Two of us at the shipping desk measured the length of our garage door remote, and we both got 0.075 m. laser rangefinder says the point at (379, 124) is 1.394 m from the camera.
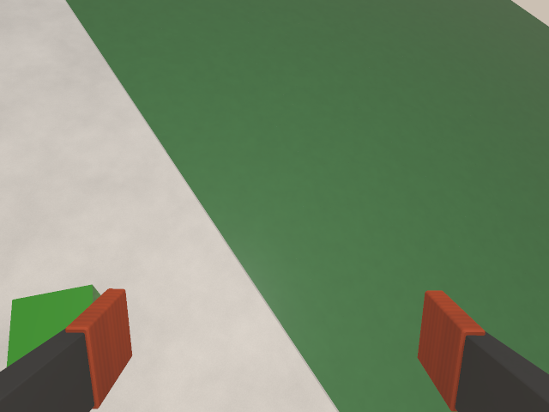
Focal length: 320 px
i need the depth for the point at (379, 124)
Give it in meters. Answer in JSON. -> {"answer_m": 1.394}
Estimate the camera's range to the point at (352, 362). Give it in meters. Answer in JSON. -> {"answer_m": 0.858}
